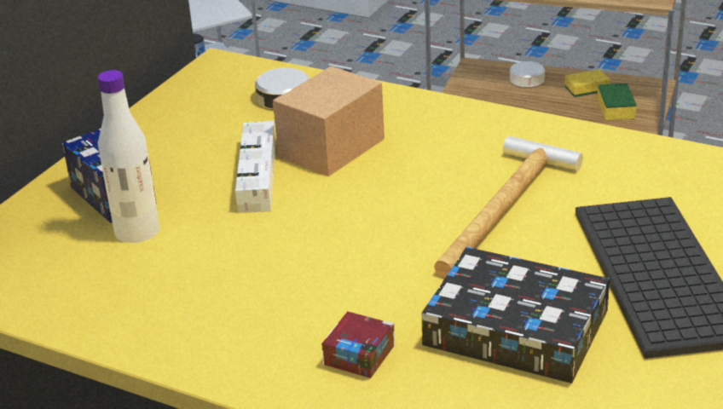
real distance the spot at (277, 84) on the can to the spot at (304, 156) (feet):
0.7
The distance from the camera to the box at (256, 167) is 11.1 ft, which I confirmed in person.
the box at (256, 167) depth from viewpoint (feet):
11.1
